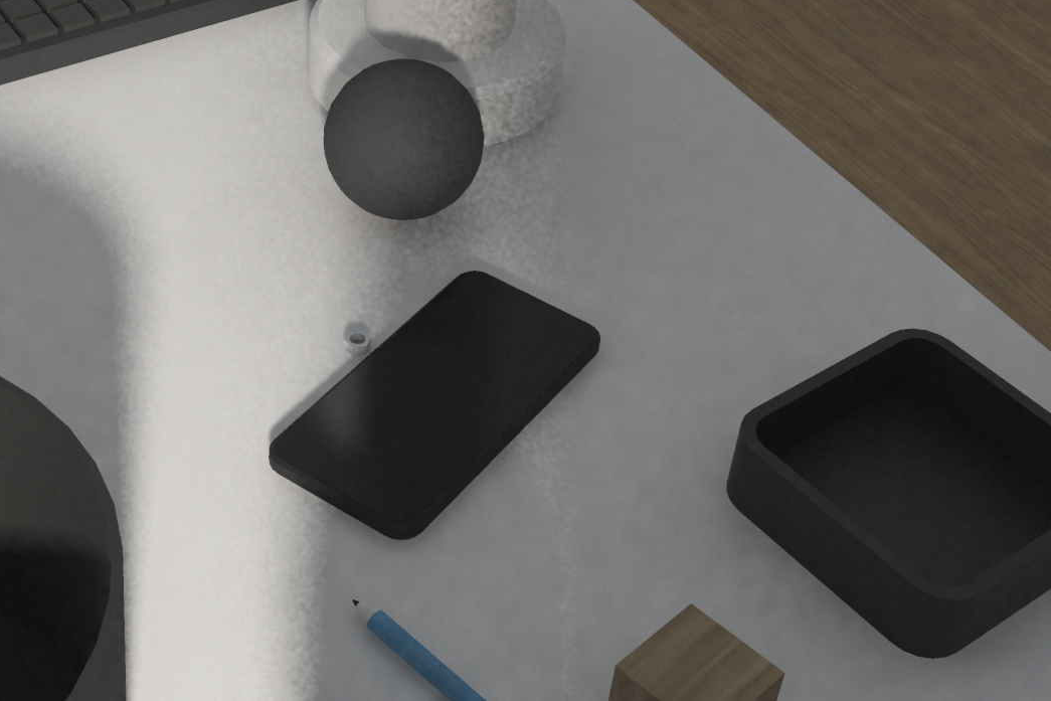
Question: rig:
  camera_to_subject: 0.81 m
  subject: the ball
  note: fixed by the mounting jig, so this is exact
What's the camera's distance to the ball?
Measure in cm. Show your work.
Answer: Distance from the camera = 81.0 cm, as given
No estimate is needed, so the answer is 81.0 cm.
